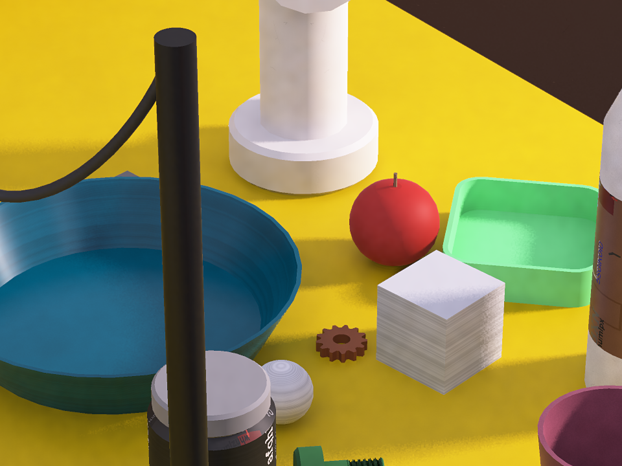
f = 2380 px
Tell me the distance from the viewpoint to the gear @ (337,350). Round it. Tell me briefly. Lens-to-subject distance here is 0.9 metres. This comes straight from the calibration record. Along the camera's viewing axis, the gear @ (337,350) is 0.9 metres out.
